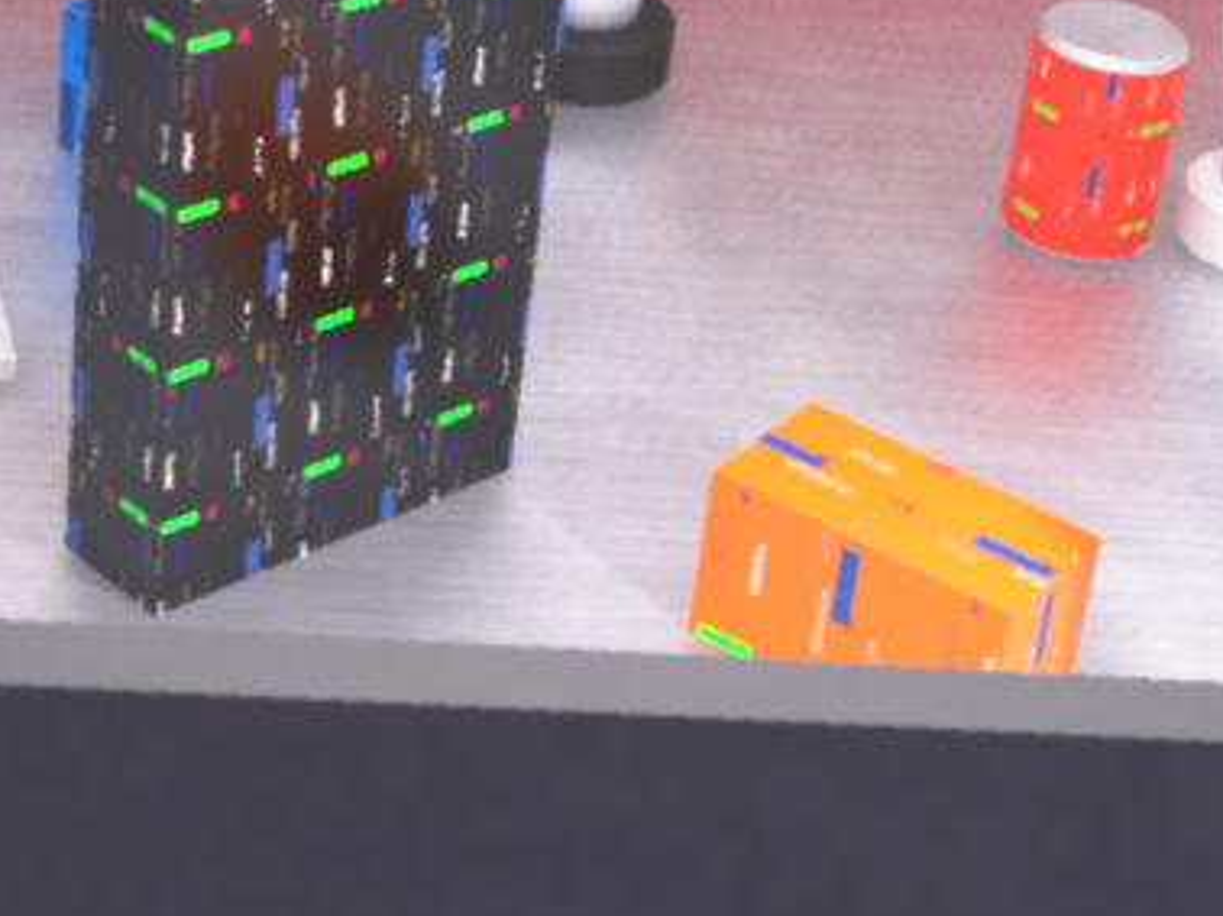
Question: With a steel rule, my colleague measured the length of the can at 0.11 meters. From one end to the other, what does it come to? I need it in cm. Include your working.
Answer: Real size ≈ 11.0 cm (your figure)
Answer: 11.0 cm
